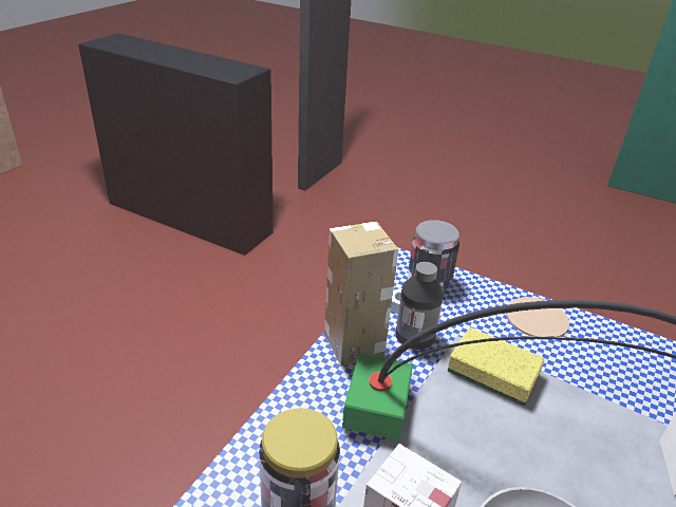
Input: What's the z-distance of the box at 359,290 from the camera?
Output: Approximately 765 mm.
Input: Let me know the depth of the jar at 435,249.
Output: About 937 mm.
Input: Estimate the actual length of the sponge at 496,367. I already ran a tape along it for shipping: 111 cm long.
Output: That 111 cm doesn't fit this picture. I'd estimate 111 mm.
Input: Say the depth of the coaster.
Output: 933 mm from the camera.
